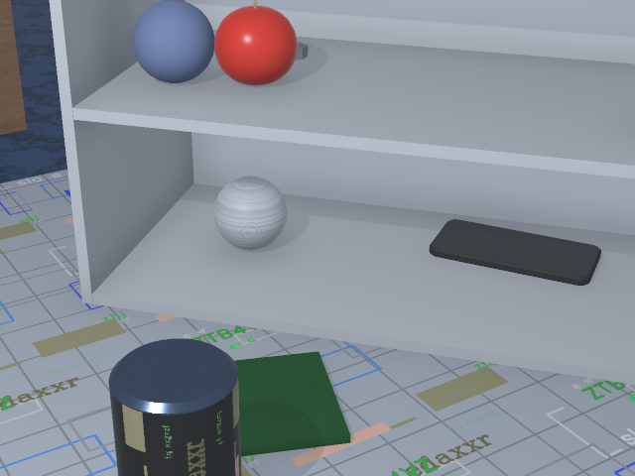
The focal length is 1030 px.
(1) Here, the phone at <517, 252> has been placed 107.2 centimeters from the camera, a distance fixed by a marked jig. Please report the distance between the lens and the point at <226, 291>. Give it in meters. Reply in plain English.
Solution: Measured from the camera, the point at <226, 291> is 1.014 m away.
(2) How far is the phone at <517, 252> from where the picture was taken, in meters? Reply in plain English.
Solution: The scene depth at the phone at <517, 252> is 1.072 m.
